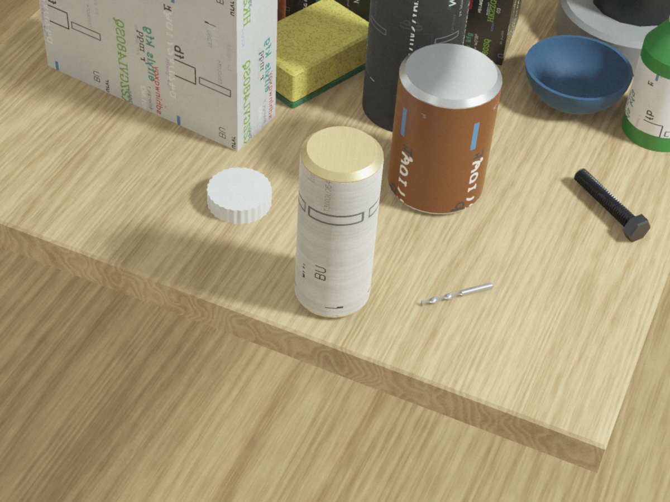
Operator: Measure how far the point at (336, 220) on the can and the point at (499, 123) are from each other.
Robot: 280 millimetres.
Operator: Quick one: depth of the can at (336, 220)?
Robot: 798 millimetres.
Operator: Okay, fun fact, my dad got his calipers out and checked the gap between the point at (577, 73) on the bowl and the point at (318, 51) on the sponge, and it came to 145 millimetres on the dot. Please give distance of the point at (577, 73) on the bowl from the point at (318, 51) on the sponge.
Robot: 145 millimetres.
